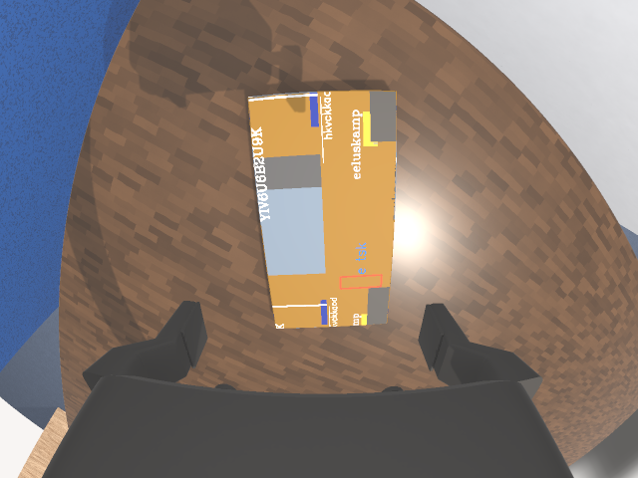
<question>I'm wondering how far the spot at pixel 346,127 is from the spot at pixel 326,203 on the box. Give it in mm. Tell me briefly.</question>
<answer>roughly 64 mm</answer>
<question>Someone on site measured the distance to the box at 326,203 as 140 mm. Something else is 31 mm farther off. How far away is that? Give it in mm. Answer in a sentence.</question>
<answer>It works out to 171 mm.</answer>
